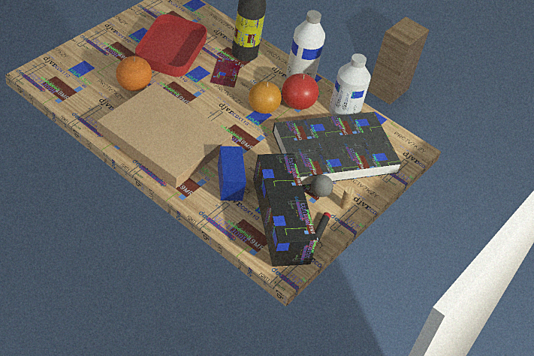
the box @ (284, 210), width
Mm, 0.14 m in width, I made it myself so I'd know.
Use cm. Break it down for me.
Physical span = 14.0 cm (your figure)
Answer: 14.0 cm
